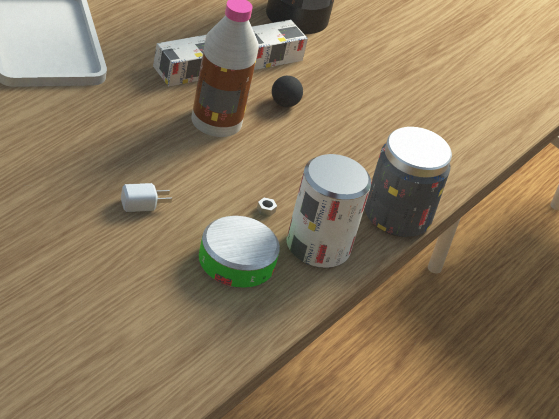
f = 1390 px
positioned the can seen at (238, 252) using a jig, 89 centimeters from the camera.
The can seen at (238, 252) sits 89 centimeters from the camera.
